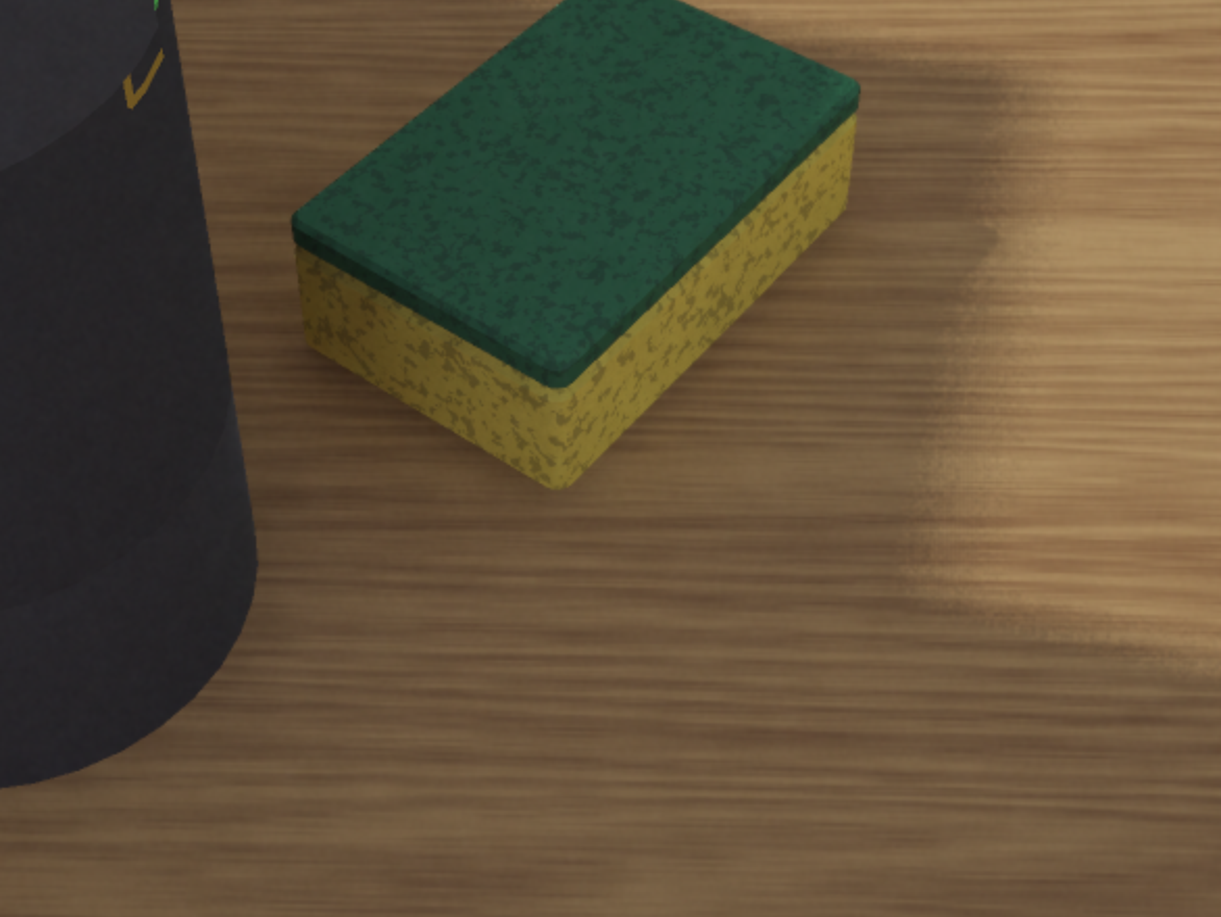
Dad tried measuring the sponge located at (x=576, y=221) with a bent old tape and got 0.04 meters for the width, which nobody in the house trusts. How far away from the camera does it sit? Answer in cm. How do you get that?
Actual size ~ 6.3 cm
Edges: (455, 85), (711, 341)
Size in the image = sqrt((711 - 455)**2 + (341 - 85)**2) = 362 px
Focal length ~ 2140 px
Depth = focal length * actual size / size in the image = 2140 * 6.3 / 362 = 37.2 cm
